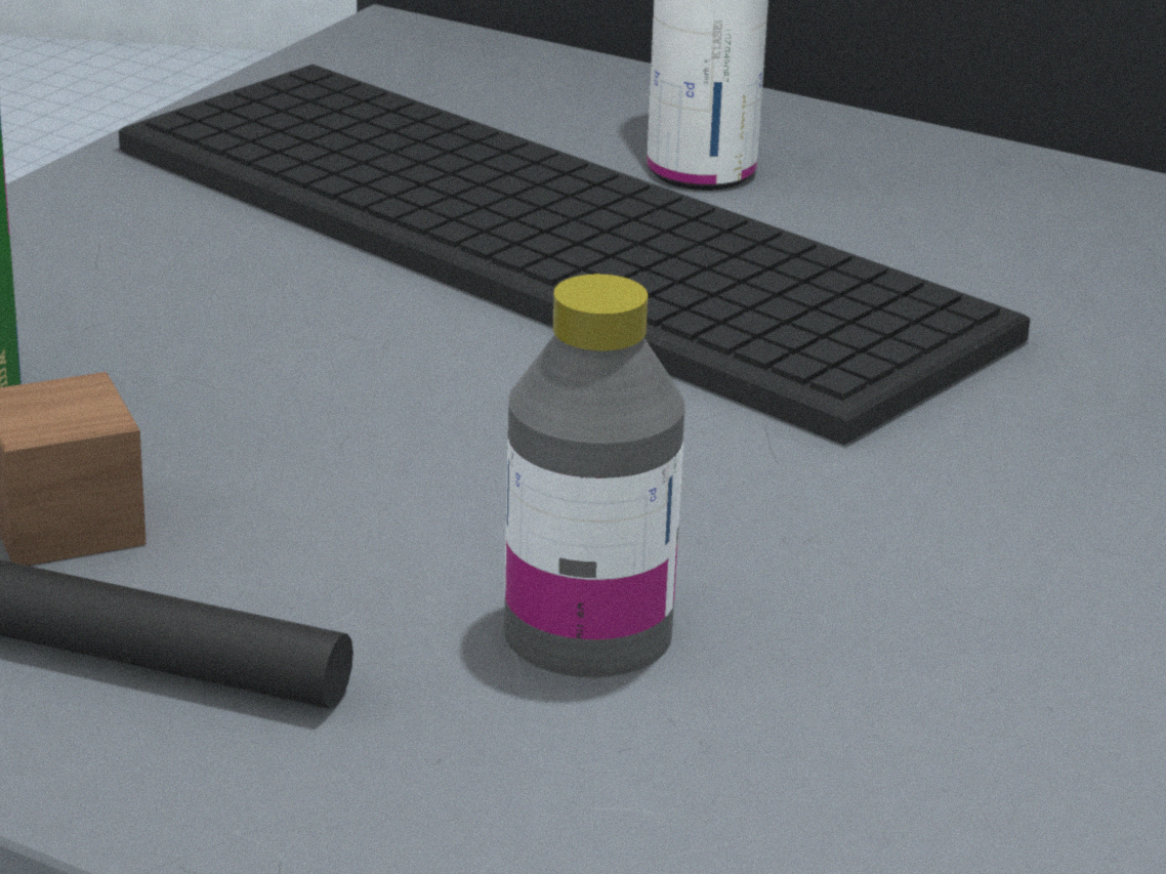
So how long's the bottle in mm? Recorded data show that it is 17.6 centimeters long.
176 mm
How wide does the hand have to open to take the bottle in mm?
74 mm
